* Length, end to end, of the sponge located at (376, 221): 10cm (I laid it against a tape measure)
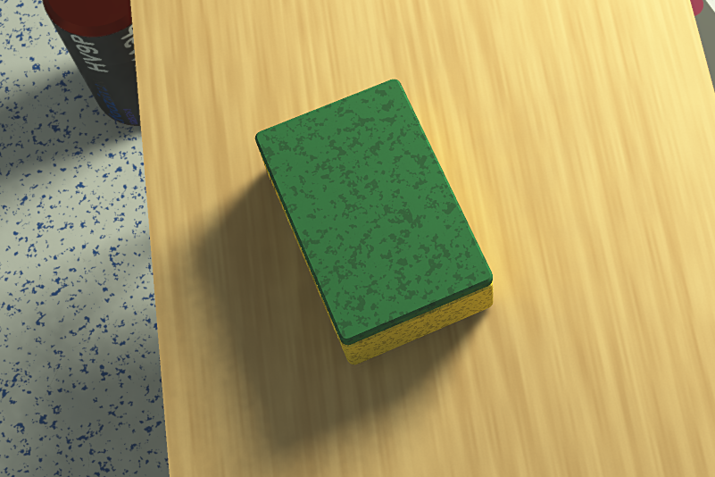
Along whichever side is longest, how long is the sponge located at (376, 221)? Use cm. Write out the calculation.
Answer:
True size = 10.0 cm (from the question)
There's nothing to calculate: the length is 10.0 cm.
